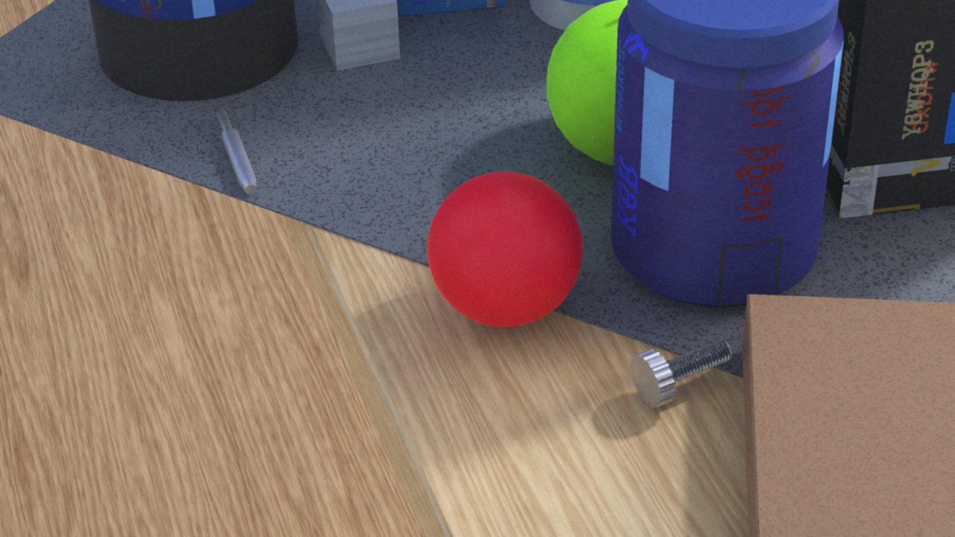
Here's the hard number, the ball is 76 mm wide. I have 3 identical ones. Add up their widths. 228 mm
